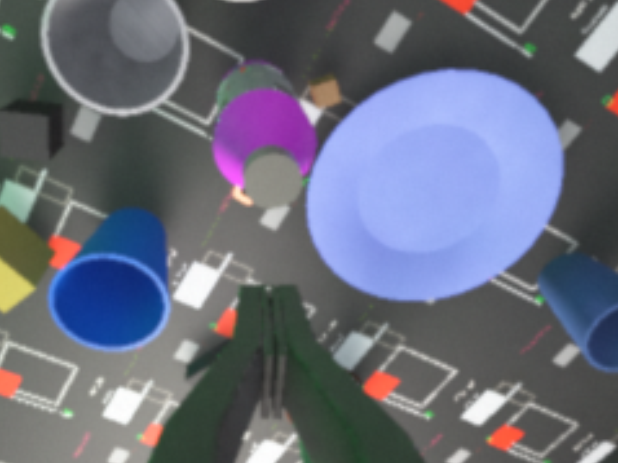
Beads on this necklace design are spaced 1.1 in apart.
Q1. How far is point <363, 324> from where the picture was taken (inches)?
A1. 20.4 in.

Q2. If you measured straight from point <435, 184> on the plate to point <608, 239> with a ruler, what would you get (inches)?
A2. 7.6 in.

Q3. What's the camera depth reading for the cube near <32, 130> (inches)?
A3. 12.7 in.

